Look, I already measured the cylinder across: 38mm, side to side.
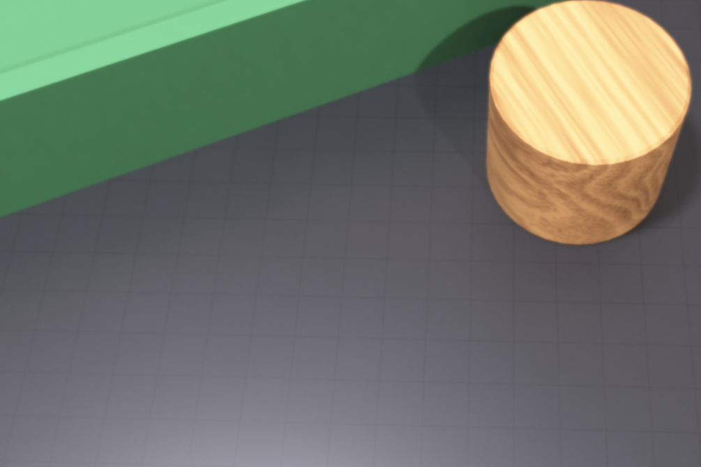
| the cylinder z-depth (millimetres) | 203 |
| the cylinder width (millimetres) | 38 |
